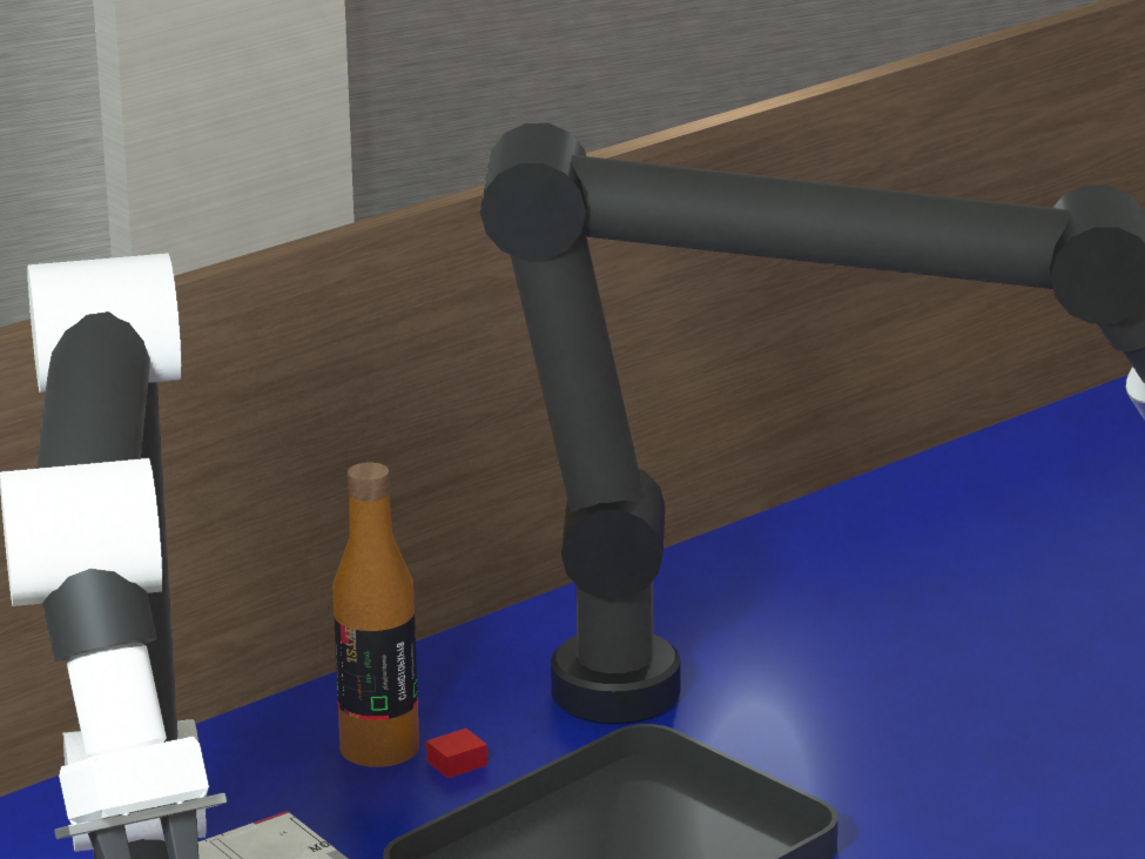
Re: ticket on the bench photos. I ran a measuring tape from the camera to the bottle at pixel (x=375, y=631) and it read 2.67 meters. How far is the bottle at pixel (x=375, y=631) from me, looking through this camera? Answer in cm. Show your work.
Distance = 267.0 cm, as given
No estimate is needed, so the answer is 267.0 cm.
